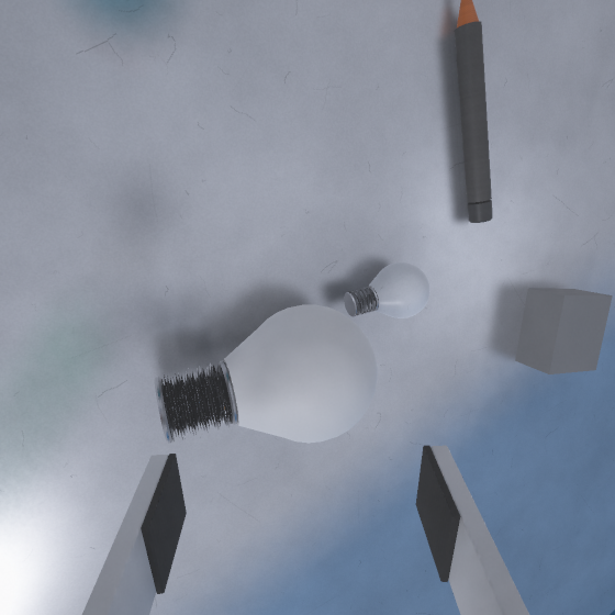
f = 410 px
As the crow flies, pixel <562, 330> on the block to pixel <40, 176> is 0.256 m.
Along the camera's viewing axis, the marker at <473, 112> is 0.192 m out.
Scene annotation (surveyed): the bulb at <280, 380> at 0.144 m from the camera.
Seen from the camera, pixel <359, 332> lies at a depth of 0.16 m.
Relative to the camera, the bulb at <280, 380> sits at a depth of 0.144 m.
